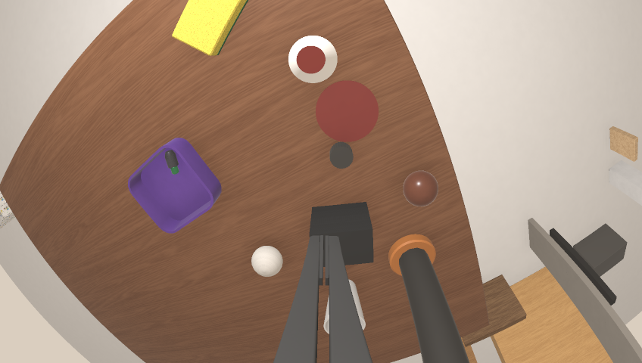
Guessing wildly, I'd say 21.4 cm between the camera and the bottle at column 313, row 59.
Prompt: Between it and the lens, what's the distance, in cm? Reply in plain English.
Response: 28.6 cm, roughly.

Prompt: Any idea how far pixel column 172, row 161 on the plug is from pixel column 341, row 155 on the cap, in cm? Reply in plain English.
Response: Somewhere around 27.5 cm.

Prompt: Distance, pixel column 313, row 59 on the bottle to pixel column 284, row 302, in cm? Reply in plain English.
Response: roughly 49.9 cm

